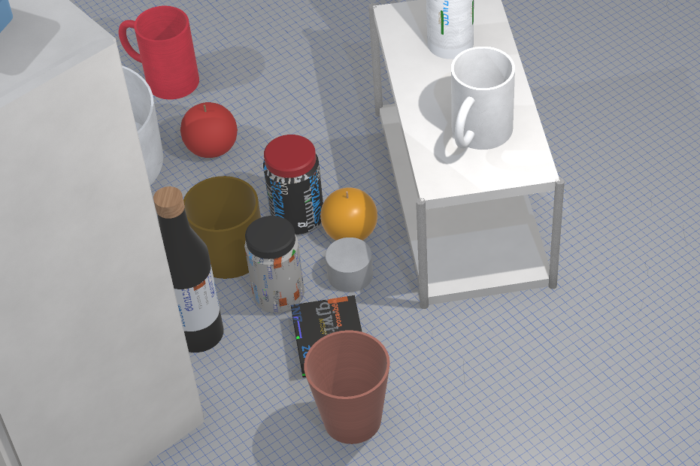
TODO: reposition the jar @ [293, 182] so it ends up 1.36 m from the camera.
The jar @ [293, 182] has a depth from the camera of 1.82 m.
